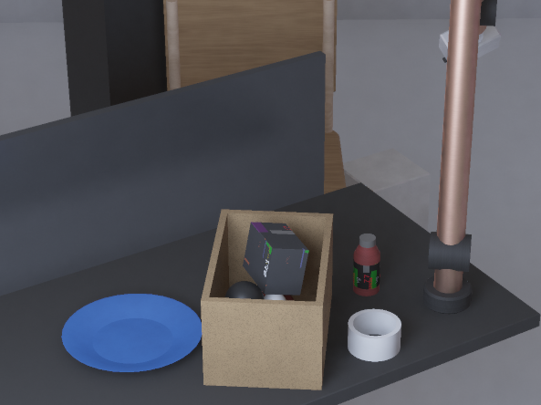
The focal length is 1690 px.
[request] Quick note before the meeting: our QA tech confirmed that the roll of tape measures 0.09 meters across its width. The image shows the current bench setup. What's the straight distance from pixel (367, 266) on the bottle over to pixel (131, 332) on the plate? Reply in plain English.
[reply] The segment joining pixel (367, 266) on the bottle and pixel (131, 332) on the plate has a length of 0.44 meters.
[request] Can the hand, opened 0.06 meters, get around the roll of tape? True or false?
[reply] false
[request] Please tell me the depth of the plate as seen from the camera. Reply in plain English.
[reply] The camera is separated from the plate by 2.98 meters.
